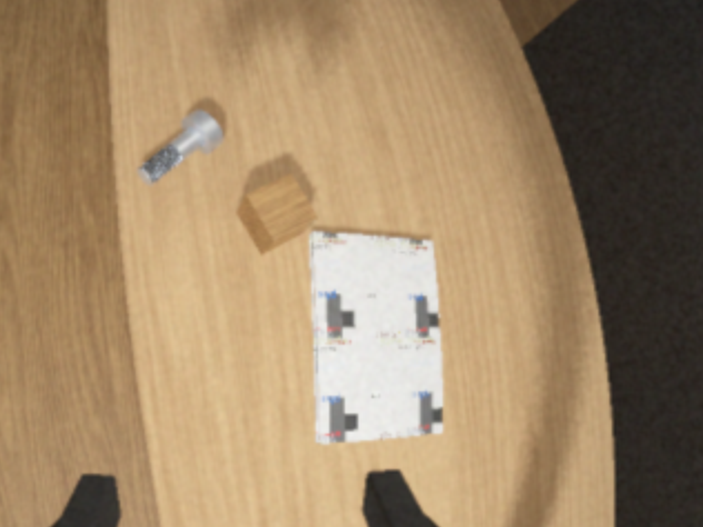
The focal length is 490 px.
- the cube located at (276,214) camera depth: 38cm
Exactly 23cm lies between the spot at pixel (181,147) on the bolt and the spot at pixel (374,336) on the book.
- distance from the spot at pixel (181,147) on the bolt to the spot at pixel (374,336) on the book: 23cm
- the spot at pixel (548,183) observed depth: 59cm
